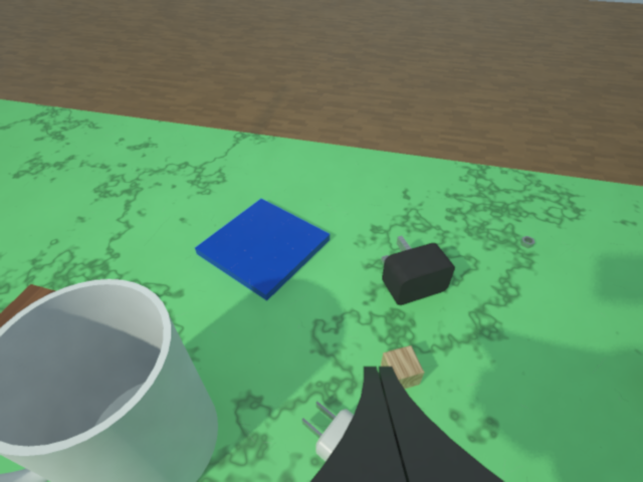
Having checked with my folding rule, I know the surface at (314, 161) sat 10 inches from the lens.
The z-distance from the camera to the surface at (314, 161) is 10 inches.
